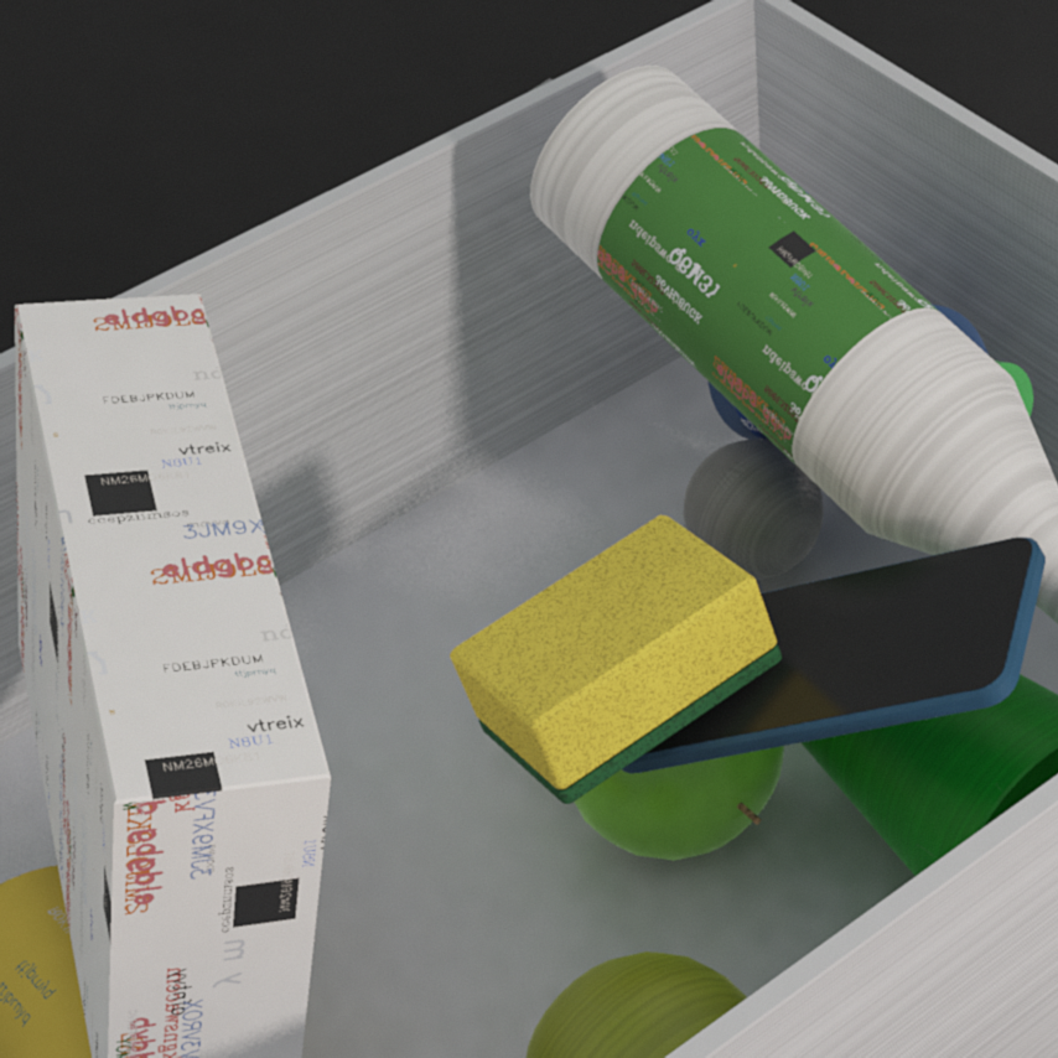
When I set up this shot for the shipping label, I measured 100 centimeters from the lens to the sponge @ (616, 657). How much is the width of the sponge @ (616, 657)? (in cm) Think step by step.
Distance from the camera ≈ 100.0 cm (as stated)
Opposite edges: (566, 576), (671, 733)
Span in the image = sqrt((671 - 566)^2 + (733 - 576)^2) = 189 px
Focal length ≈ 2730 px
Real span = distance from the camera * span in the image / focal length = 100.0 * 189 / 2730 = 6.9 cm
